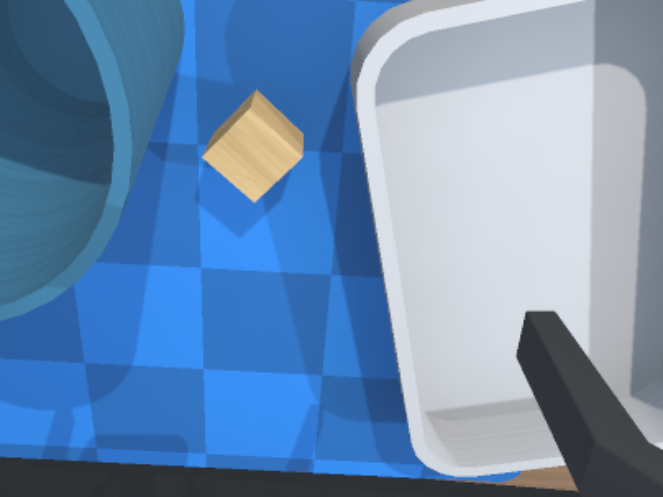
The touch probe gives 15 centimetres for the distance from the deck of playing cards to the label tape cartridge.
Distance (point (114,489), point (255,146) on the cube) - 157 centimetres
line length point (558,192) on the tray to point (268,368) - 14 centimetres
